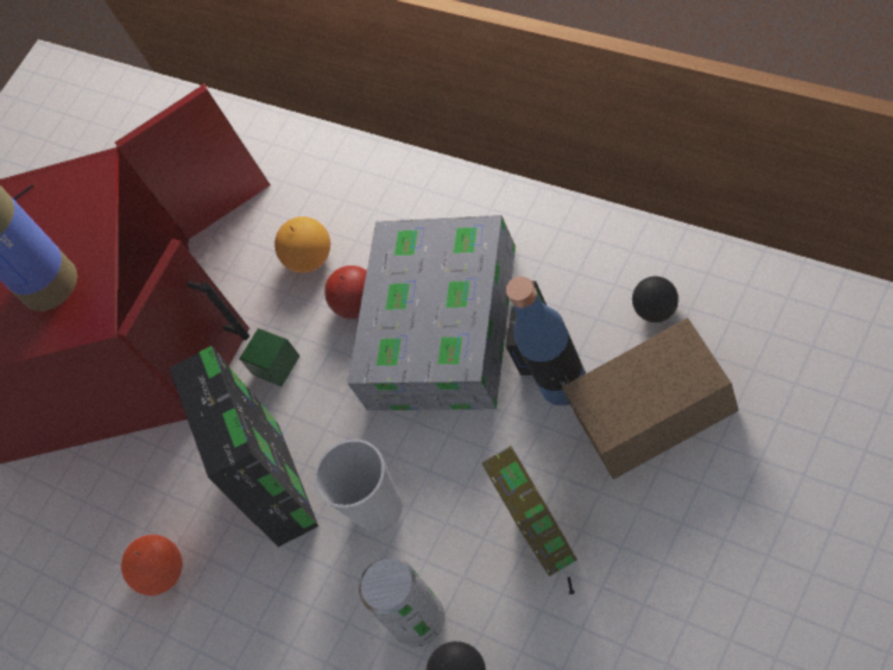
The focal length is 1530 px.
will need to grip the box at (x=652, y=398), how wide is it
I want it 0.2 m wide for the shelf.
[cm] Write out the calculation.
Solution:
Depth ≈ 173.5 cm
Edges: (587, 433), (716, 362)
Span in the image = √((716 − 587)² + (433 − 362)²) = 147 px
Real span = depth × span in the image ÷ focal length = 173.5 × 147 ÷ 1530 = 16.7 cm
